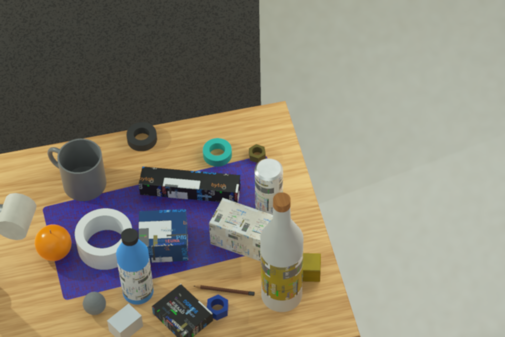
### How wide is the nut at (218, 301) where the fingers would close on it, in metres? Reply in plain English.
Edge to edge, the nut at (218, 301) spans 0.04 m.

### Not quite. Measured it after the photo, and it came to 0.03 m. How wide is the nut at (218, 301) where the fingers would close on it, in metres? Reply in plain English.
Width-wise, the nut at (218, 301) comes in at 0.03 m.

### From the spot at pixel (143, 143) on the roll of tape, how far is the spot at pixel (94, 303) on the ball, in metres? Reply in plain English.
A string stretched from the spot at pixel (143, 143) on the roll of tape to the spot at pixel (94, 303) on the ball would measure 0.33 m.

